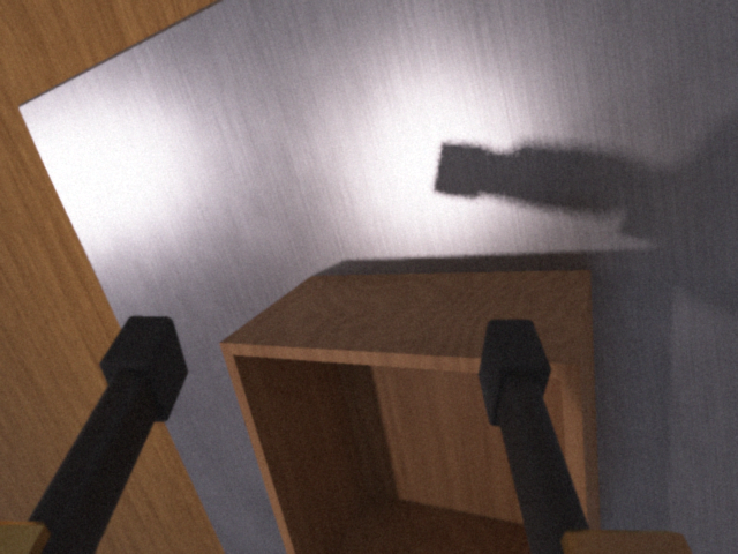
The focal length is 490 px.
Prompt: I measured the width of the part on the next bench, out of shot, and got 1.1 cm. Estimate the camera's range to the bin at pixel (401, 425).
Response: 23.8 cm.

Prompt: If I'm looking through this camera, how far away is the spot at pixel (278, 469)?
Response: Depth: 19.9 cm.

